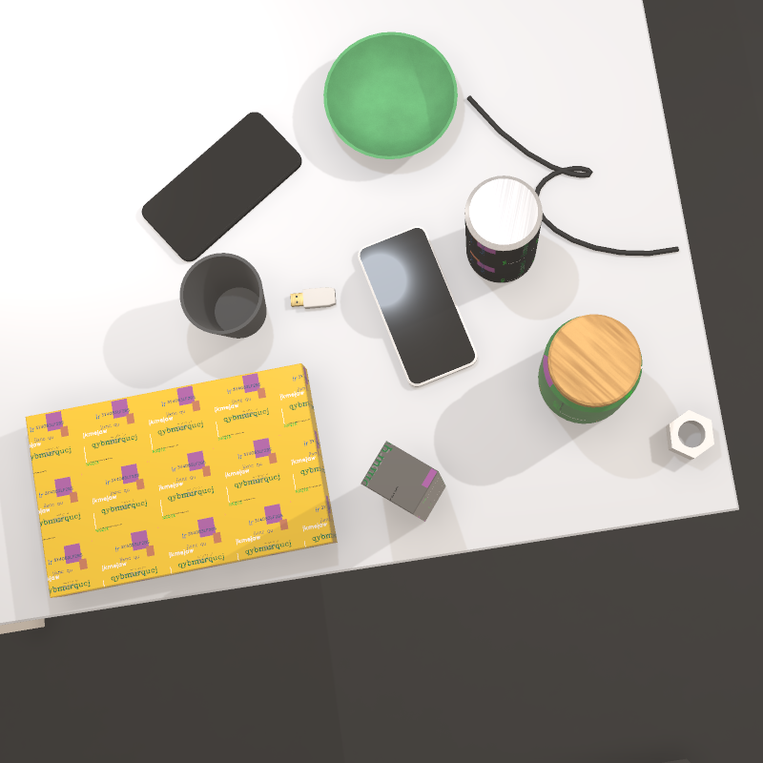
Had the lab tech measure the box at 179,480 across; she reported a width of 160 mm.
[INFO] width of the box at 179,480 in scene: 160 mm
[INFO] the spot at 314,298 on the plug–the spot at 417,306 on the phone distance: 94 mm
